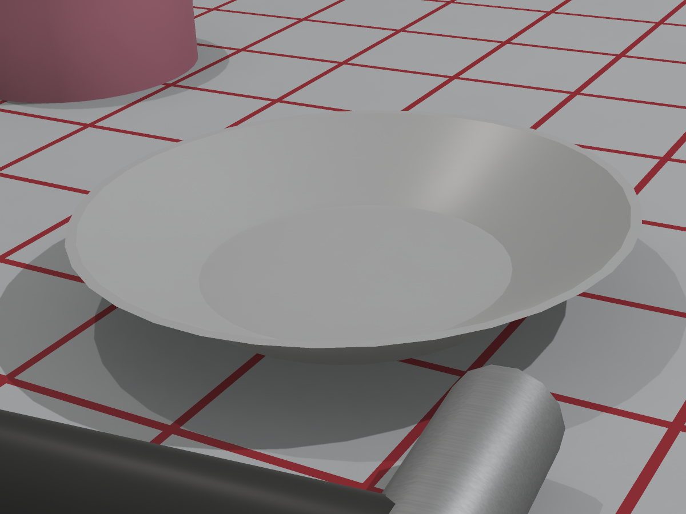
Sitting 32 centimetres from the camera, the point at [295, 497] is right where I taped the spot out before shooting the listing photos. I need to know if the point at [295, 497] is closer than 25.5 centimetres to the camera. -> nope
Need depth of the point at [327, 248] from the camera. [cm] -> approximately 51.2 centimetres
